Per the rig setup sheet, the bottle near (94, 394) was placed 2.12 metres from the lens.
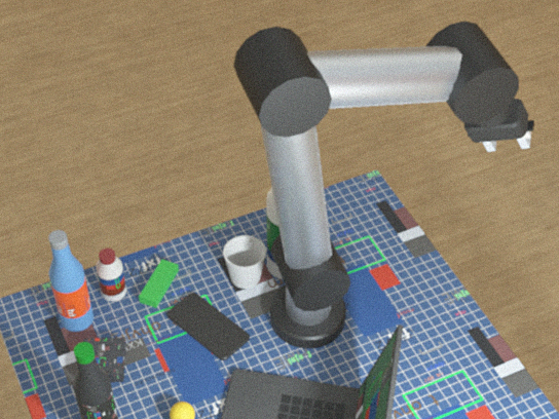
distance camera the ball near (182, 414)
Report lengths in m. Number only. 2.25
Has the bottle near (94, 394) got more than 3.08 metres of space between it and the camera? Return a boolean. false
